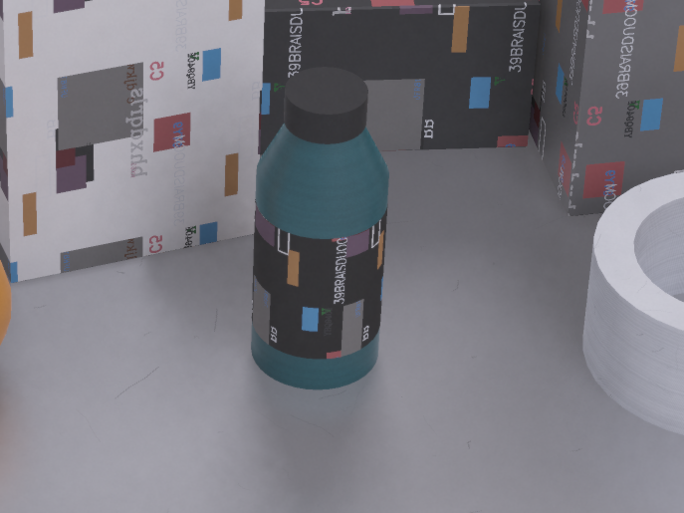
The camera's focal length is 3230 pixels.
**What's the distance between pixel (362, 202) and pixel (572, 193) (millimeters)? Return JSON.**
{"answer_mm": 157}

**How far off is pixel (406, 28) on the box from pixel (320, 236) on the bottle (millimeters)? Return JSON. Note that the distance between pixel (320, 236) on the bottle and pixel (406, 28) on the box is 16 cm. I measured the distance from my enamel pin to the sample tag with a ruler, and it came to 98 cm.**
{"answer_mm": 160}

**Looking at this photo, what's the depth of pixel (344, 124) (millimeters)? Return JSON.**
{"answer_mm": 1157}

